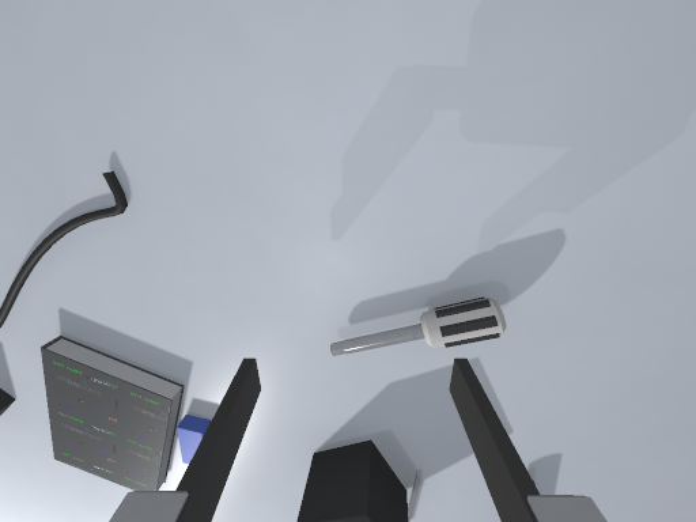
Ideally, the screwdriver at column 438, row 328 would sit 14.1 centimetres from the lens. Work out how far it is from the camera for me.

Estimated at 16.2 centimetres.

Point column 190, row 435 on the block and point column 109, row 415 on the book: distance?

Somewhere around 7.7 centimetres.

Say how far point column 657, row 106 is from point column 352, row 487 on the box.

They're about 29.3 centimetres apart.

